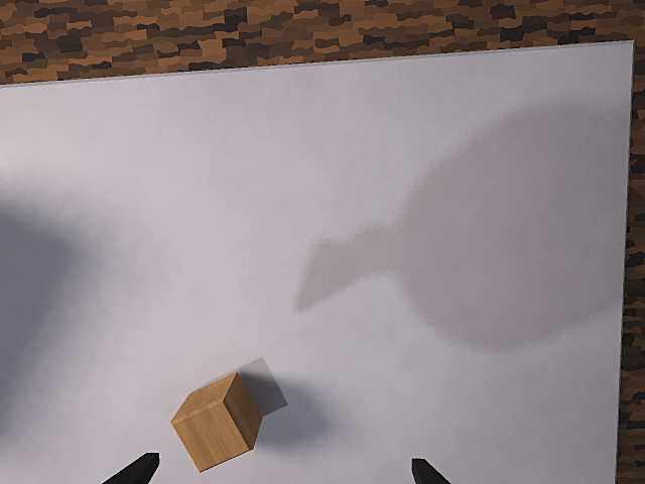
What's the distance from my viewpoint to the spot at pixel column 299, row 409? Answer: 21.5 centimeters
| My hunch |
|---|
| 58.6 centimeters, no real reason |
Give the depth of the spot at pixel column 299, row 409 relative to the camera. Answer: 21.5 centimeters
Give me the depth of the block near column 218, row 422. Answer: 18.7 centimeters
